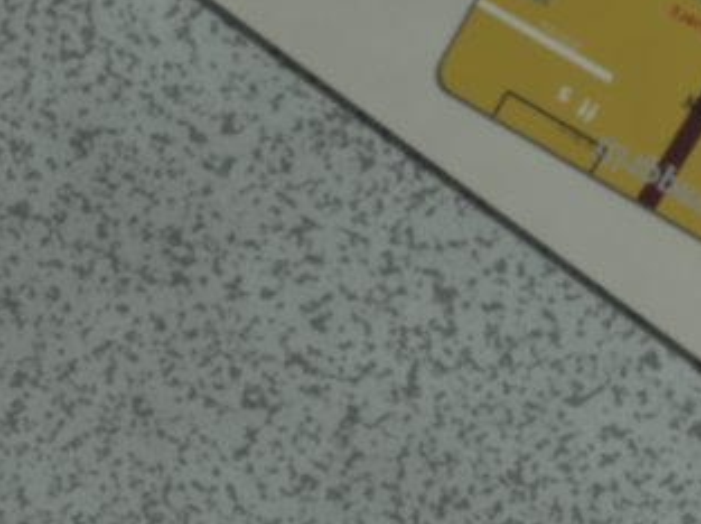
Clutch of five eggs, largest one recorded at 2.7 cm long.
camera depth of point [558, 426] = 16 cm
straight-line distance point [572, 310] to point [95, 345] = 7.4 cm
